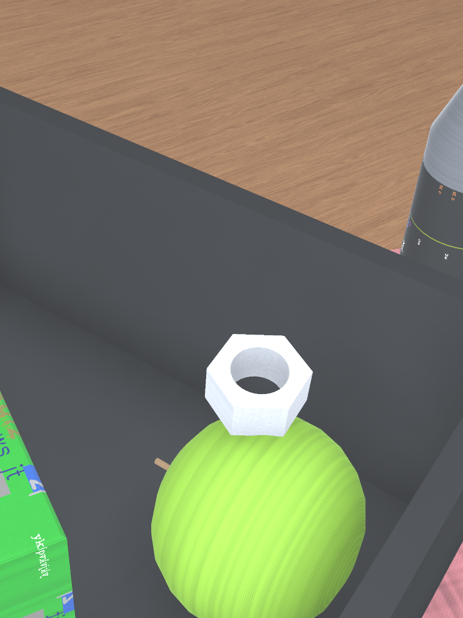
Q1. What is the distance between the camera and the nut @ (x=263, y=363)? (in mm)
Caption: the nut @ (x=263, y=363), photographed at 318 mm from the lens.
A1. 318 mm.

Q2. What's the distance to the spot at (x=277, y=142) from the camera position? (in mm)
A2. Around 1924 mm.

